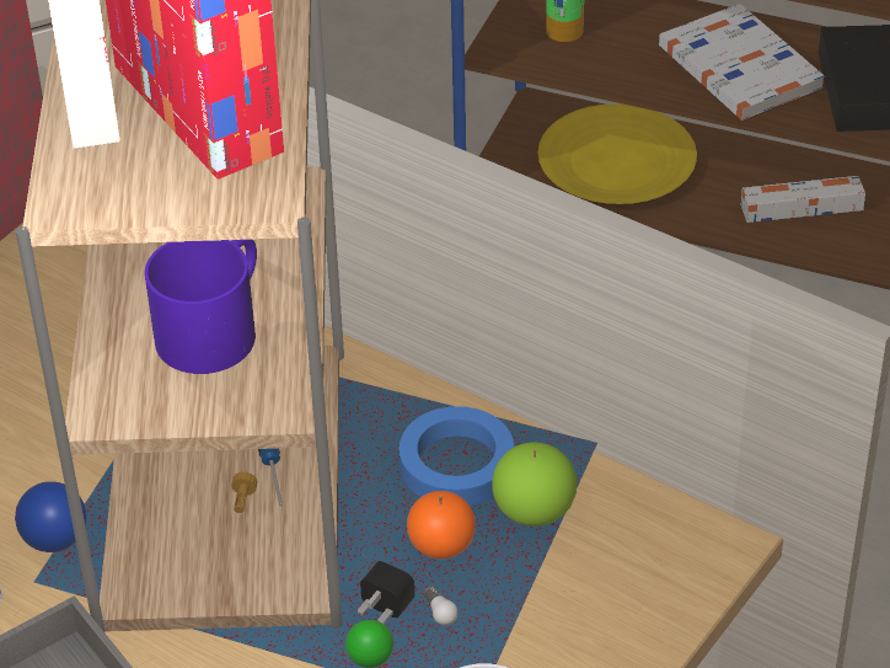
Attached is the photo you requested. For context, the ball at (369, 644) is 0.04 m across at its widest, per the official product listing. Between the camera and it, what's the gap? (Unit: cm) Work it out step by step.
Real span = 4.0 cm (as stated)
Opposite edges: (346, 644), (392, 644)
Span in the image = 392 − 346 = 46 px
Focal length ≈ 2340 px
Depth = focal length × real span ÷ span in the image = 2340 × 4.0 ÷ 46 = 203.5 cm
